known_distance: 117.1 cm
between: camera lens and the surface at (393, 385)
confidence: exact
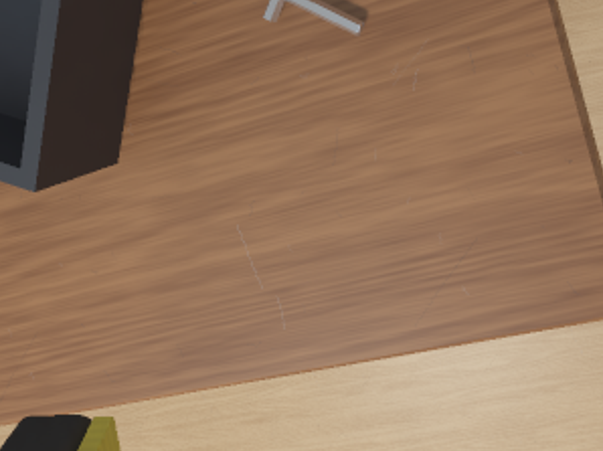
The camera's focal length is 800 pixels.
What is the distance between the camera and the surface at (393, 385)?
117.1 cm
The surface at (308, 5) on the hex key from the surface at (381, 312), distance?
about 12.5 cm
